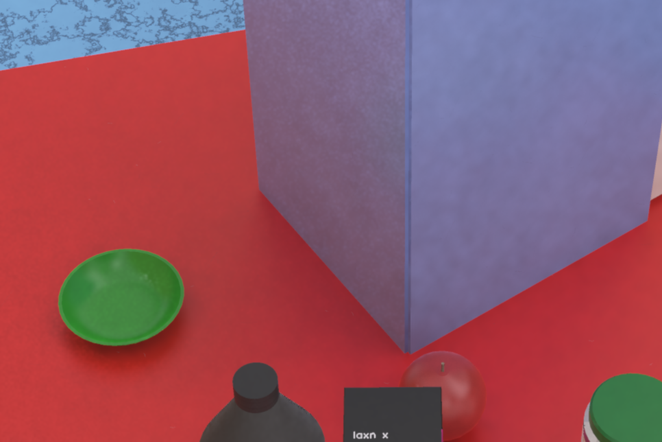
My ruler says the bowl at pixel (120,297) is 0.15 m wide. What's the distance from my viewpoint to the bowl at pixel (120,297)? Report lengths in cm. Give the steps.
Physical span = 15.0 cm, as given
Opposite edges: (59, 297), (183, 297)
Span in the image = 183 - 59 = 124 px
Focal length ≈ 1820 px
Depth = focal length * physical span / span in the image = 1820 * 15.0 / 124 = 220.2 cm
